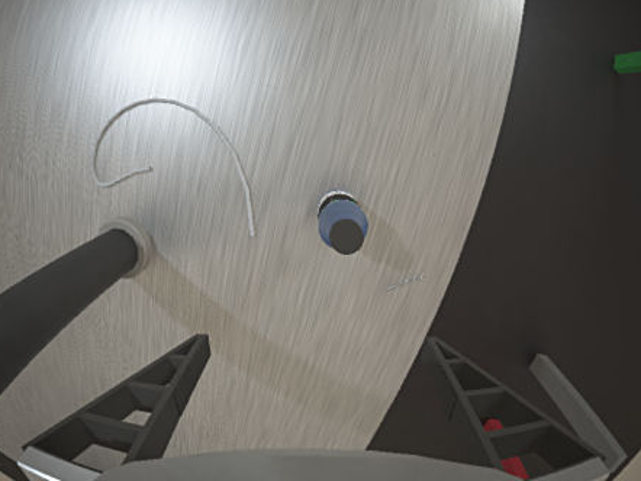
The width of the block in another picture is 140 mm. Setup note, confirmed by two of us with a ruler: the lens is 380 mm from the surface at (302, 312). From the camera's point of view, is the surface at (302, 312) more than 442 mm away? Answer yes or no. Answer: No.
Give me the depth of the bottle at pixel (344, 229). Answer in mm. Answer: Approx. 237 mm.
